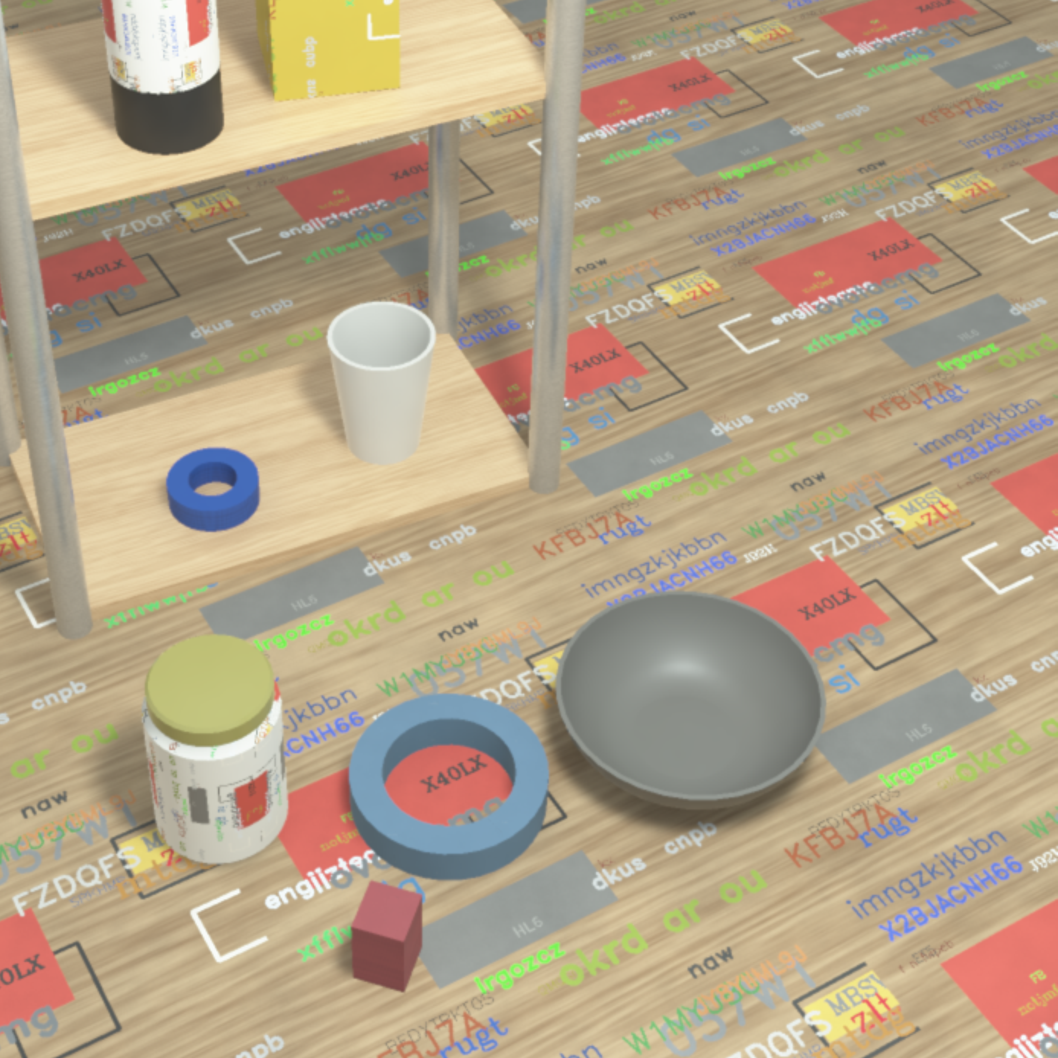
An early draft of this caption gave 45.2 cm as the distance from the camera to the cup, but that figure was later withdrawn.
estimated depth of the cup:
133.4 cm
